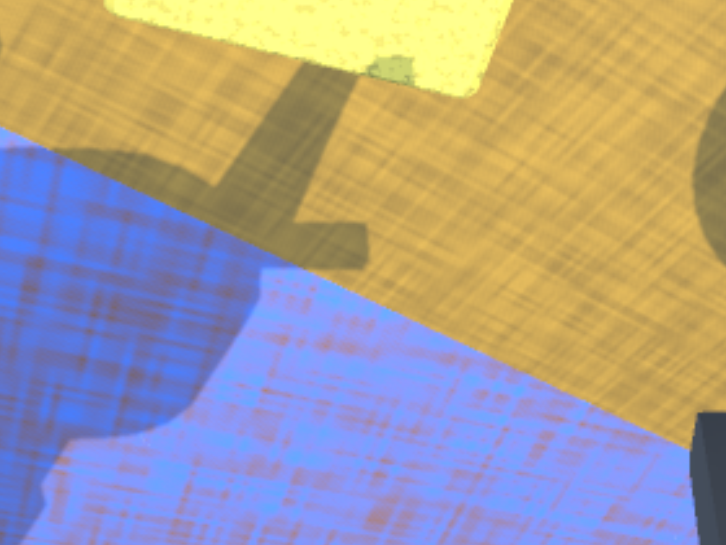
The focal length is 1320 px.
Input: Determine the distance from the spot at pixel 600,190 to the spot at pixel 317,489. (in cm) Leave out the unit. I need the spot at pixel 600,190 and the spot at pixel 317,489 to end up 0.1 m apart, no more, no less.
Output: 12.8
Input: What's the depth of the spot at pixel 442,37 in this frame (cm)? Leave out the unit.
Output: 21.8
